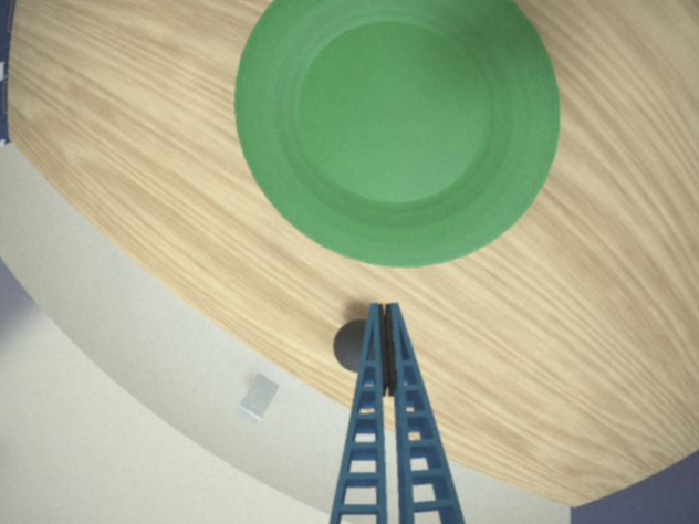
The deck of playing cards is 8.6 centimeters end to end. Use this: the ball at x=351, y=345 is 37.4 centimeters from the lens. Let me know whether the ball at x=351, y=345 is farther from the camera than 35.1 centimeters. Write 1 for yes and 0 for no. 1
